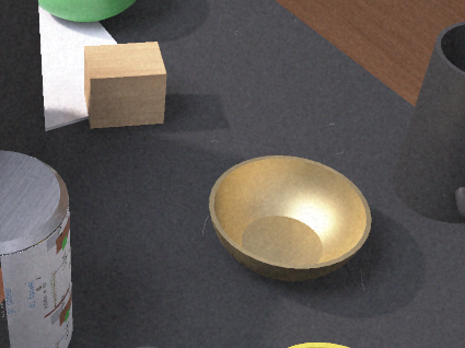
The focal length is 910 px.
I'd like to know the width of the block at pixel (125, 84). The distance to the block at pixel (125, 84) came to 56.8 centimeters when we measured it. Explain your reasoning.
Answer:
Depth = 56.8 cm, as given
Opposite edges: (85, 87), (166, 82)
Size in the image = sqrt((166 - 85)^2 + (87 - 82)^2) = 81 px
Physical size = depth * size in the image / focal length = 56.8 * 81 / 910 = 5.1 cm
